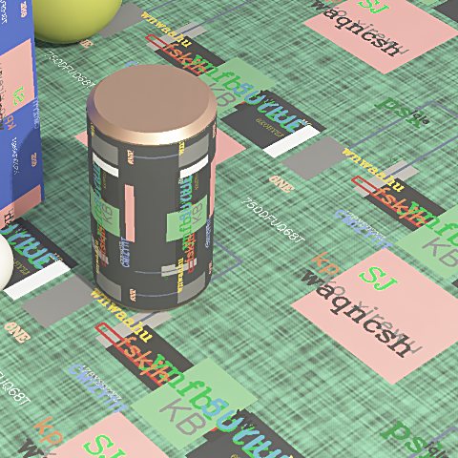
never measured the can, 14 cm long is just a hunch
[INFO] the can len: 13 cm
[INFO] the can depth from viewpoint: 79 cm
